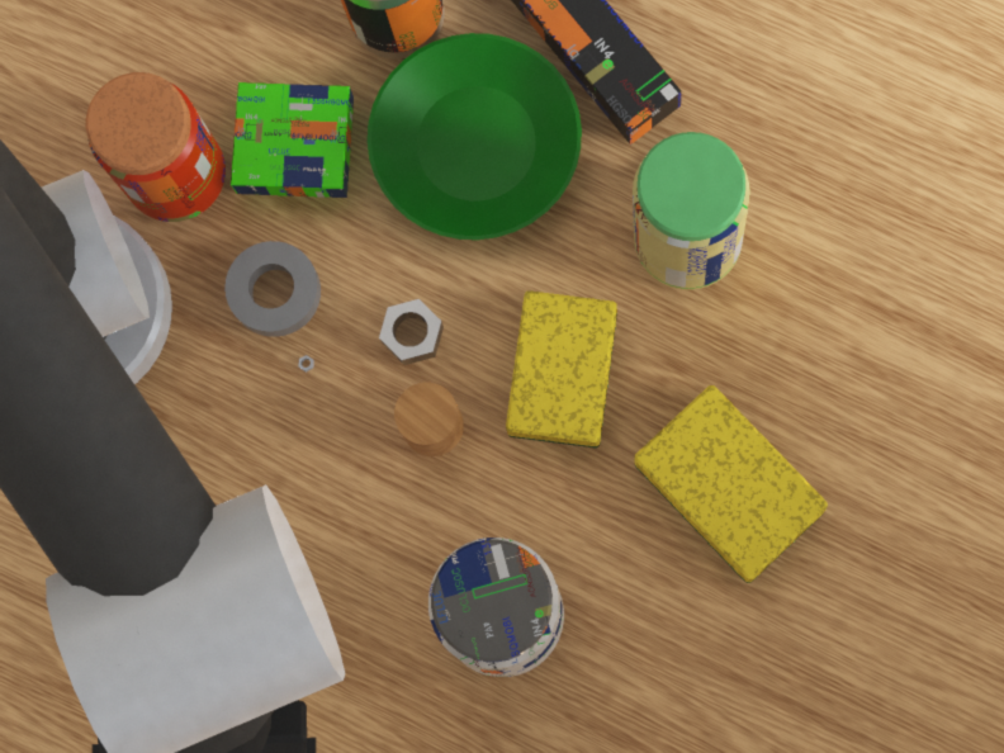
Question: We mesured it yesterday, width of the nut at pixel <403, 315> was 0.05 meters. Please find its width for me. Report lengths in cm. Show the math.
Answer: Real size = 5.0 cm (your figure)
No estimate is needed, so the answer is 5.0 cm.
